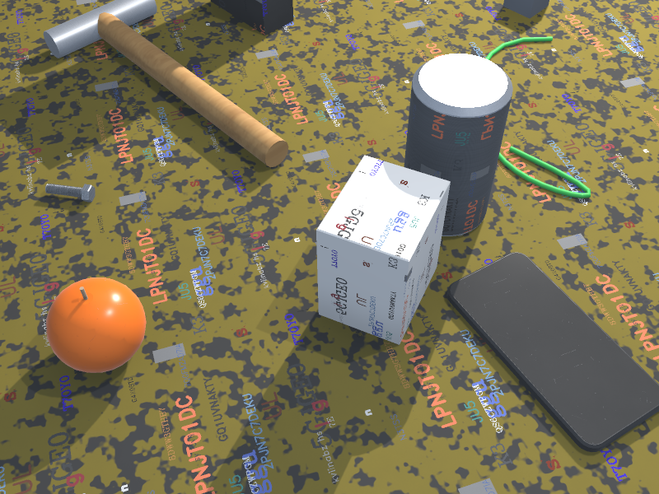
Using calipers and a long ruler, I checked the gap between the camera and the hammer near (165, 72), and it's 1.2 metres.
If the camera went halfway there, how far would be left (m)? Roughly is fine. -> 0.6 metres
